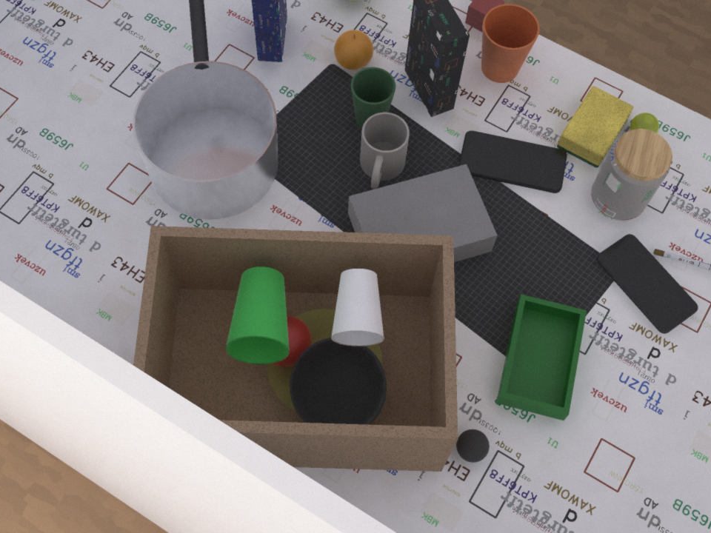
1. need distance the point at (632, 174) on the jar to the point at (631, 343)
Approximately 23.4 cm.
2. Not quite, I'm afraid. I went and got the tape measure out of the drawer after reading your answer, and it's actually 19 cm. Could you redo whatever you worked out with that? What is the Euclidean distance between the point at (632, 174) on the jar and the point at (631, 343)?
Straight line: 19 cm.
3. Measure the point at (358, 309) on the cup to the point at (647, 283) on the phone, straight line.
I get 36.9 cm.
